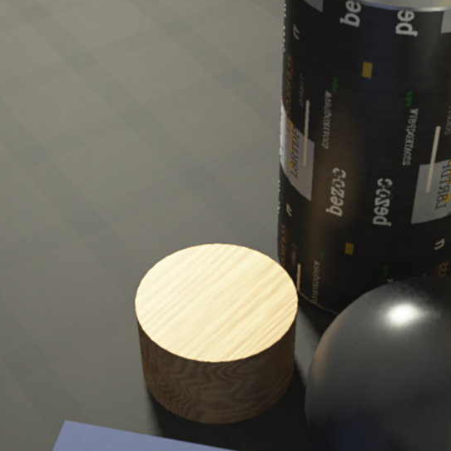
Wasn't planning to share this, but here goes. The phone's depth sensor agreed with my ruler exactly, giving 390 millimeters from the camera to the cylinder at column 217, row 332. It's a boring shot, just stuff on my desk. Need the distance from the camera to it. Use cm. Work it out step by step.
Depth = 39.0 cm (given)
There's nothing to calculate: the depth is 39.0 cm.
